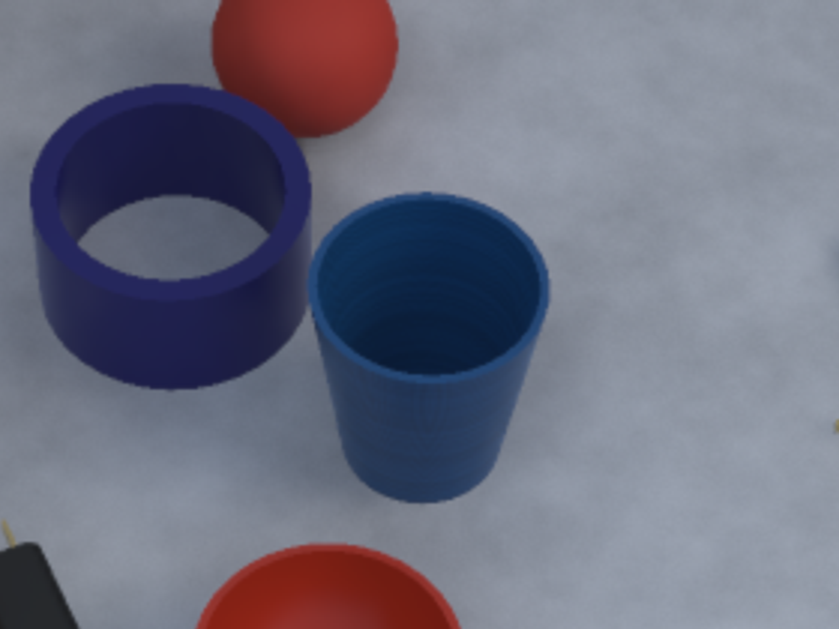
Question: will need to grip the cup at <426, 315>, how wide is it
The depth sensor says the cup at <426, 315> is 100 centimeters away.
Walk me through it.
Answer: Distance from the camera = 100.0 cm (given)
Opposite edges: (309, 308), (522, 379)
Apparent size = √((522 − 309)² + (379 − 308)²) = 225 px
Focal length ≈ 3280 px
Physical size = distance from the camera × apparent size / focal length = 100.0 × 225 / 3280 = 6.9 cm
